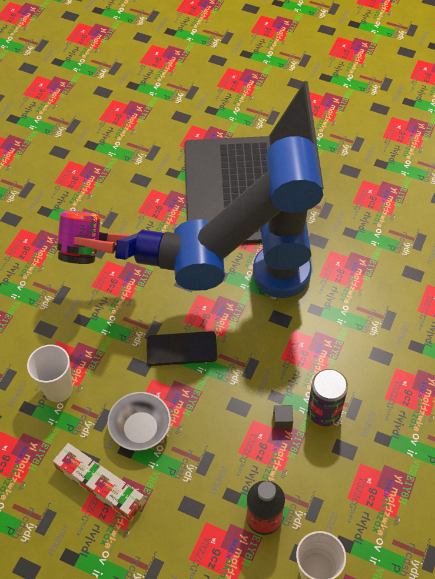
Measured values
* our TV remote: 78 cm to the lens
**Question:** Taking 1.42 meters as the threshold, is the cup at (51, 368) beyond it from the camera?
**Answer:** Yes

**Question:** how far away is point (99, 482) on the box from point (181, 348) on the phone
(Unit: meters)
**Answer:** About 0.33 meters

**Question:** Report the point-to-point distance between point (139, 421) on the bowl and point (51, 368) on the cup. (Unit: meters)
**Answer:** About 0.2 meters

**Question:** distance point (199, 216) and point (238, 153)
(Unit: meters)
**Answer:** About 0.21 meters

